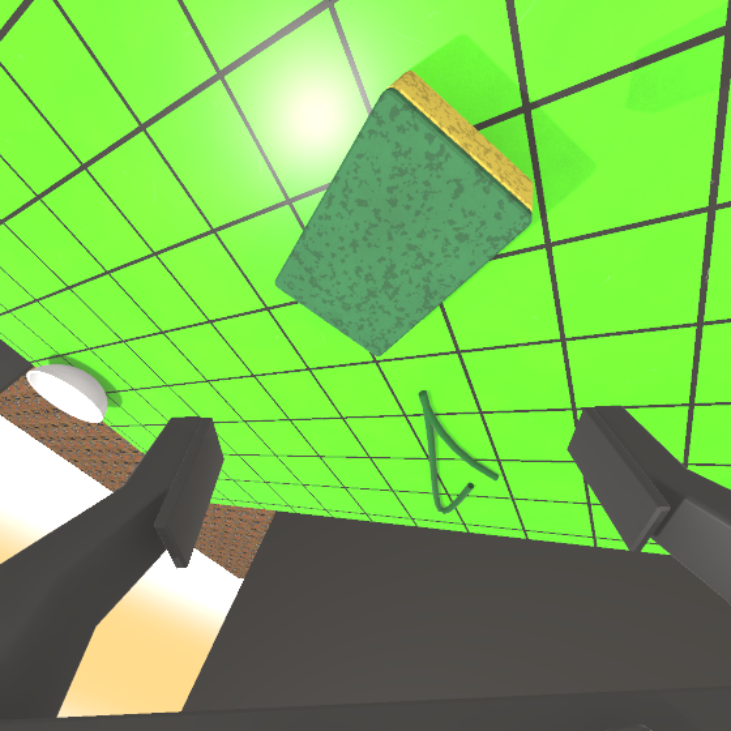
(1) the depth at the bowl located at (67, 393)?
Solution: about 447 millimetres
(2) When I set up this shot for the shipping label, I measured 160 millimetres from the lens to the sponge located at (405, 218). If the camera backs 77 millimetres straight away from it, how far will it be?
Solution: 237 millimetres
